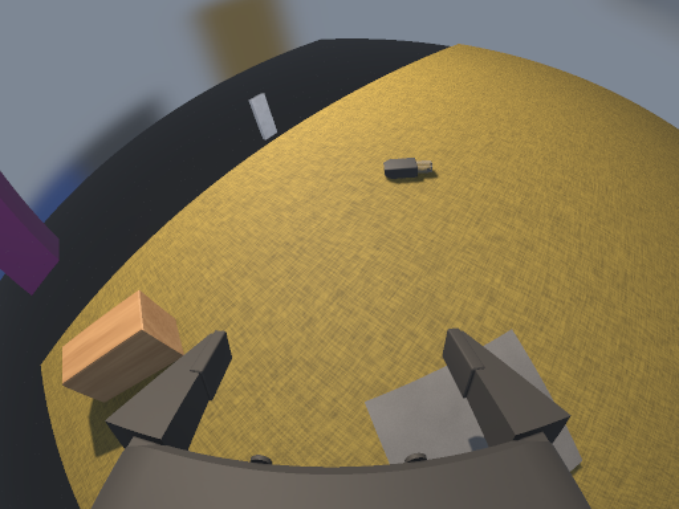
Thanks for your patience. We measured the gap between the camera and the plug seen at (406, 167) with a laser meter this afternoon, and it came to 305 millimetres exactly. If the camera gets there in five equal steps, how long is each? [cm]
6.1 cm.
